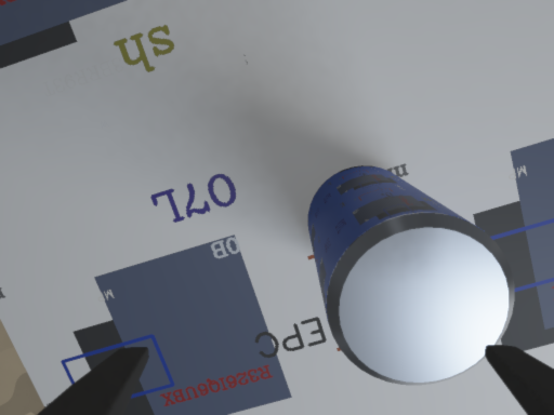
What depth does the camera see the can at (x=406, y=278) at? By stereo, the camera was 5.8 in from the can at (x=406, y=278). 5.8 in.
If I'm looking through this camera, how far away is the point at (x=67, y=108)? About 10 in.
